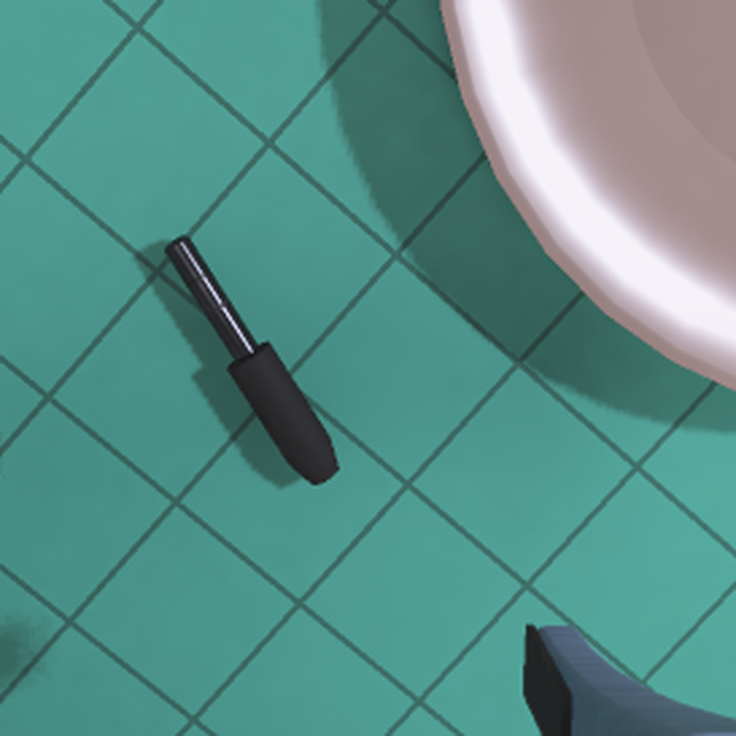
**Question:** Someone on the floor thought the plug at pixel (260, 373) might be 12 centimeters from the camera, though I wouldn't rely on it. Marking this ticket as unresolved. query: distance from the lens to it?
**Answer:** 24.6 centimeters

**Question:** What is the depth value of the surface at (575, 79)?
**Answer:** 23.9 centimeters

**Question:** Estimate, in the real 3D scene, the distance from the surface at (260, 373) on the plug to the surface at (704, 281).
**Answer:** 9.6 centimeters

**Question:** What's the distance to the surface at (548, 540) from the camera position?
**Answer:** 27.4 centimeters

